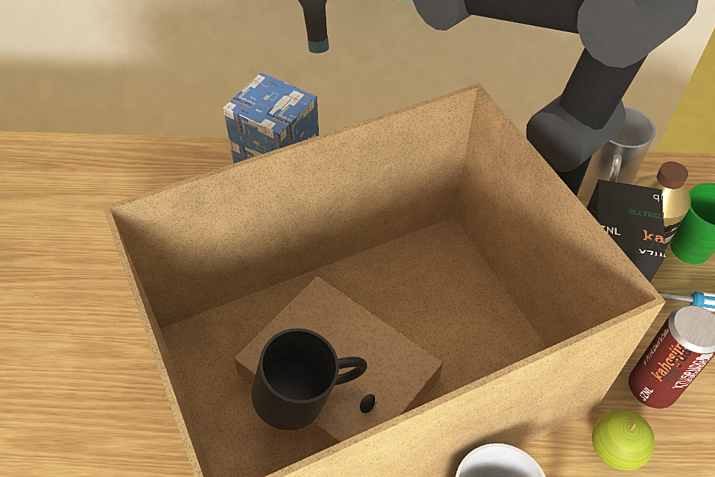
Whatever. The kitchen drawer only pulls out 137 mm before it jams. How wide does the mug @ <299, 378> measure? 98 mm
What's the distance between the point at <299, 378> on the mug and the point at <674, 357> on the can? 369 mm
